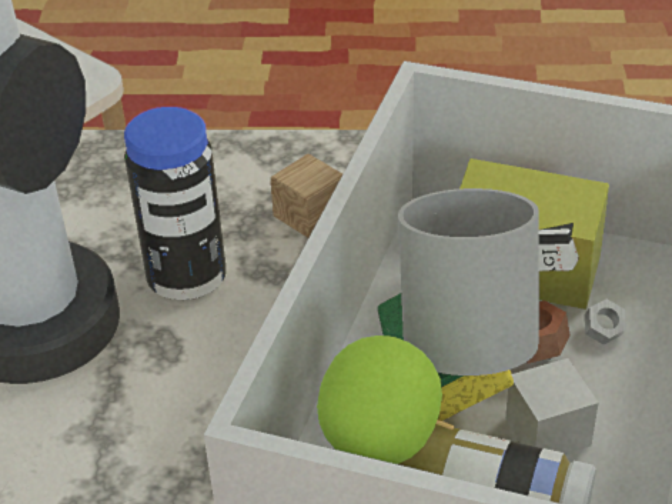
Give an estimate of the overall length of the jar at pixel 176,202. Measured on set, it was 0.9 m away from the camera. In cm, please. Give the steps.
Depth: about 90.0 cm (your figure)
Endpoints: (162, 107), (186, 298)
Size in pixels = sqrt((186 - 162)^2 + (298 - 107)^2) = 193 px
Focal length: about 1280 px
Actual size = depth * size in pixels / focal length = 90.0 * 193 / 1280 = 13.6 cm
